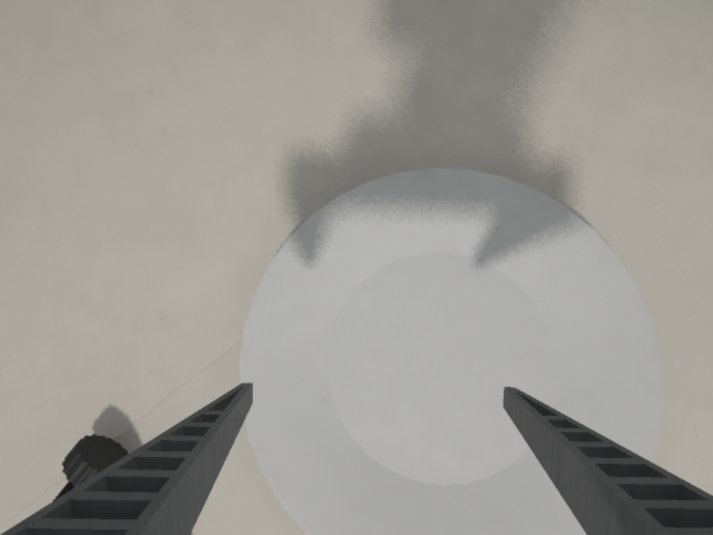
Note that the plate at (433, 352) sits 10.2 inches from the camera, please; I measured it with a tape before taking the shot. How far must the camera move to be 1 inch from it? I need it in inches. 9.2 inches
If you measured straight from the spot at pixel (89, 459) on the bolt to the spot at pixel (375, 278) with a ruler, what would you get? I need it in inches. about 7.7 inches
